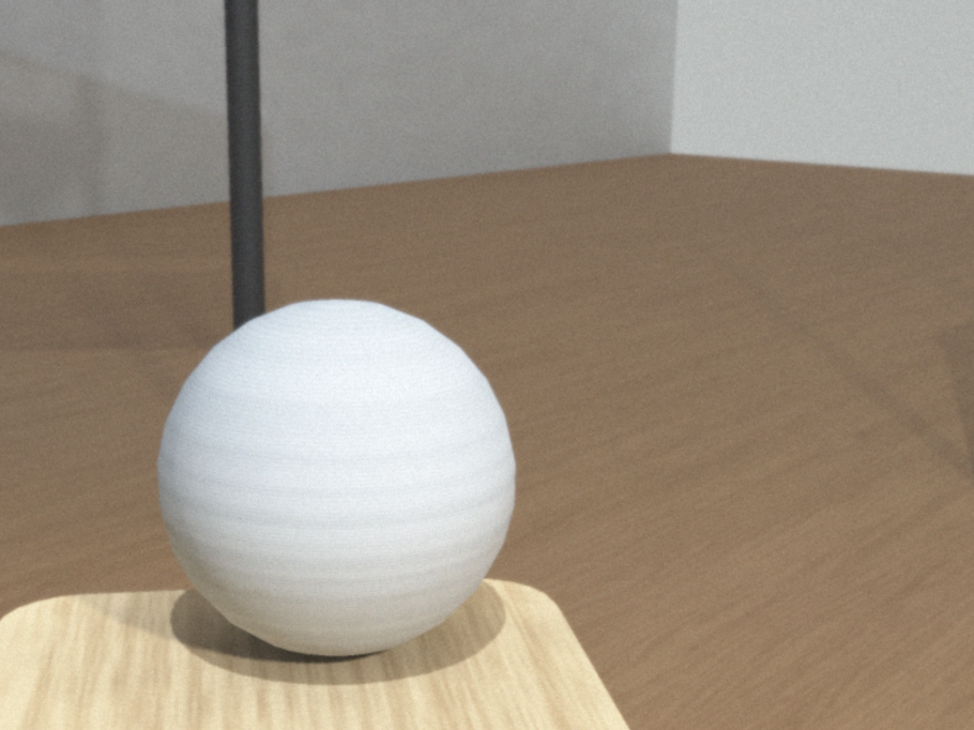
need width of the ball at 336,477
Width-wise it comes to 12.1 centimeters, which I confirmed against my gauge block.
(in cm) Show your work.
Real size: about 12.1 cm, as given
No estimate is needed, so the answer is 12.1 cm.
